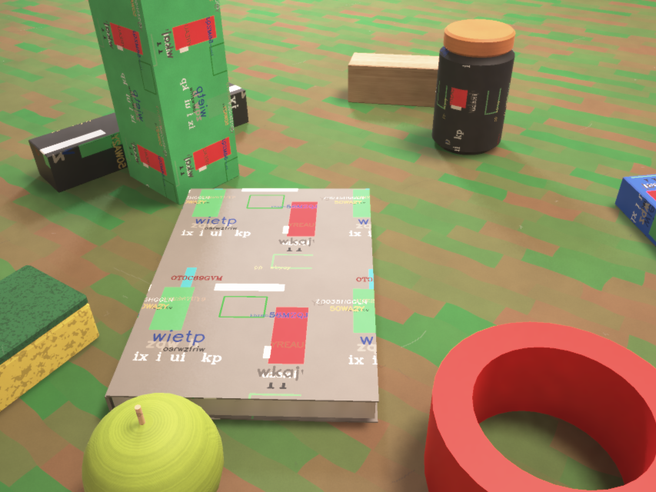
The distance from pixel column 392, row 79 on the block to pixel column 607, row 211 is 26.1 cm.
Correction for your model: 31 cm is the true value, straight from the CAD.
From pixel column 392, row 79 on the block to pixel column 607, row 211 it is 31 cm.
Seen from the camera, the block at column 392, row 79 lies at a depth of 75.3 cm.
